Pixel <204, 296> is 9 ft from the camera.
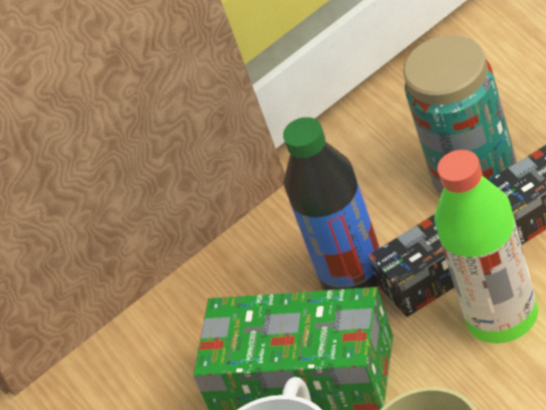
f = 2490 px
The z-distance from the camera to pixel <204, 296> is 9 ft.
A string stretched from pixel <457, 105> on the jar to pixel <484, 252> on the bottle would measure 0.7 ft.
